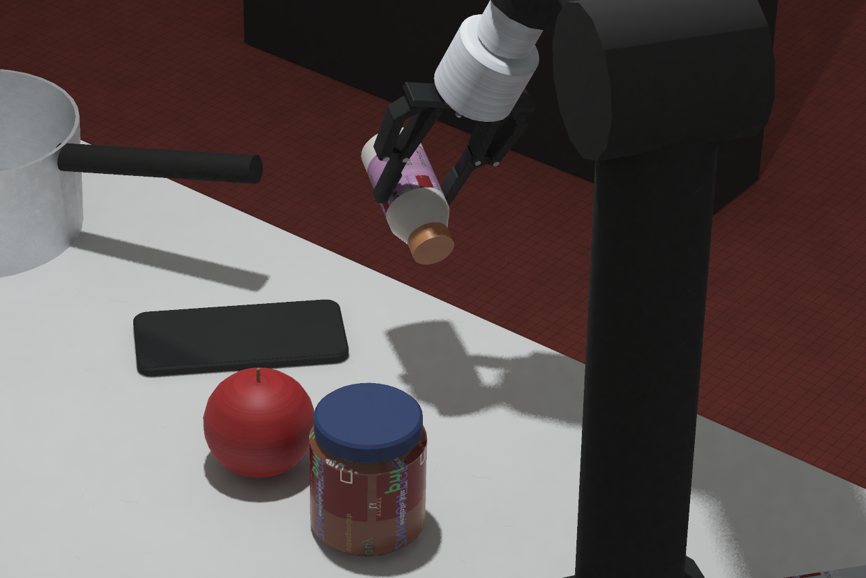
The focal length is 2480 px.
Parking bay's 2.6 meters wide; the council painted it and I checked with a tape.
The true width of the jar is 0.08 meters.
